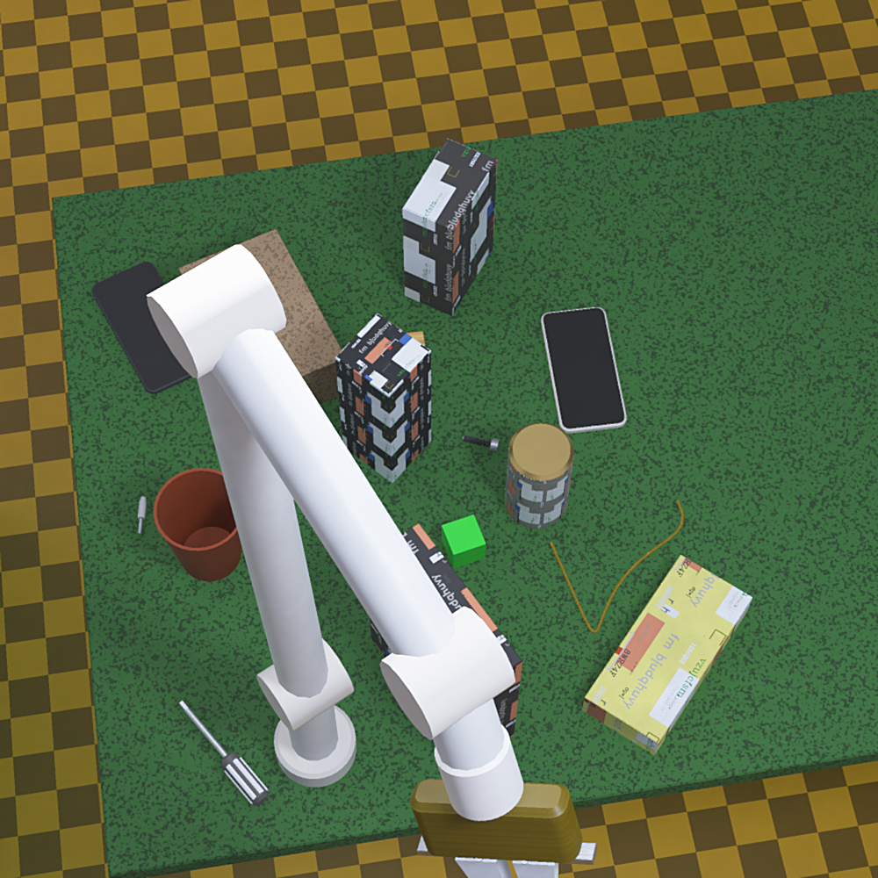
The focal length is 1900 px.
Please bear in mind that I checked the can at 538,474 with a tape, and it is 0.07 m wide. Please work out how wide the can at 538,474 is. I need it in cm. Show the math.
True span ≈ 7.0 cm (given)
No estimate is needed, so the answer is 7.0 cm.
